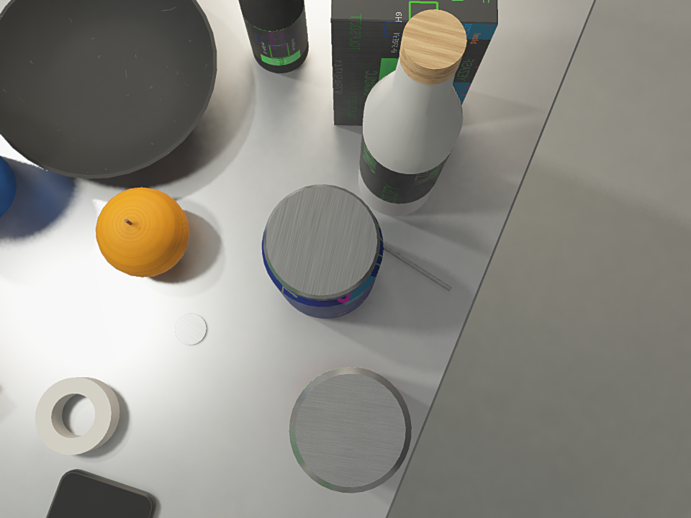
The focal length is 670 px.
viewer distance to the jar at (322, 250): 0.406 meters
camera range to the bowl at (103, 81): 0.547 meters
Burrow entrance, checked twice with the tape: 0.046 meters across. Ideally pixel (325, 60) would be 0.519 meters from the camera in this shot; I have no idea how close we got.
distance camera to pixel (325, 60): 0.555 meters
